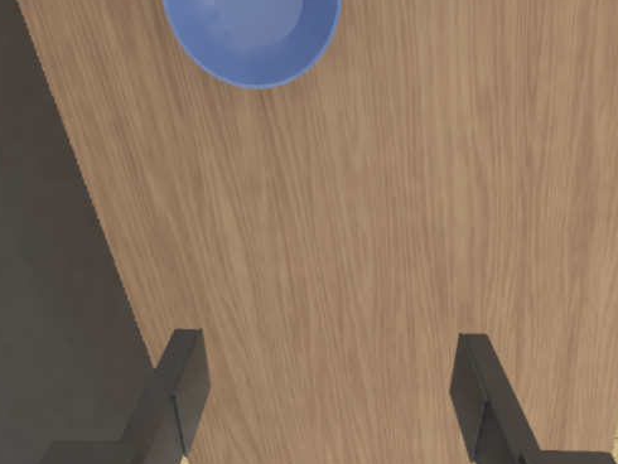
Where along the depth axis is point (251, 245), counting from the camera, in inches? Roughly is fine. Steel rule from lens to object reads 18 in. 18 in
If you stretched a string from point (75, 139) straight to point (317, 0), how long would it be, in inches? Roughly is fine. 10 in
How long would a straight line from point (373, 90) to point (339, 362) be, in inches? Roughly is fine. 12 in
